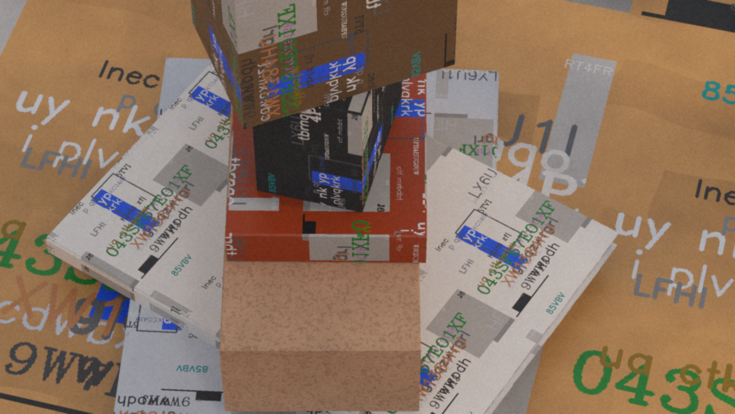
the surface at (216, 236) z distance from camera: 1.06 m
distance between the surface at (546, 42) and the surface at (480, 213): 0.14 m
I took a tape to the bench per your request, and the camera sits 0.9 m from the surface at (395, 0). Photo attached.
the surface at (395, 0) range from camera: 0.9 m
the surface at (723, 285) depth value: 1.08 m
